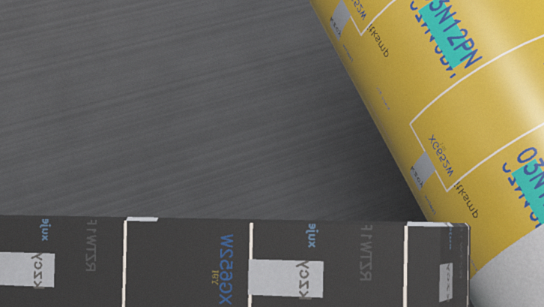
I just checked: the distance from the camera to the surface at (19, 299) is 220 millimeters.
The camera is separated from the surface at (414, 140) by 264 millimeters.
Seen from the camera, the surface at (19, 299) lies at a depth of 220 millimeters.
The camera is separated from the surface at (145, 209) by 418 millimeters.
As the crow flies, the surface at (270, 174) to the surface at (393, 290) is 251 millimeters.
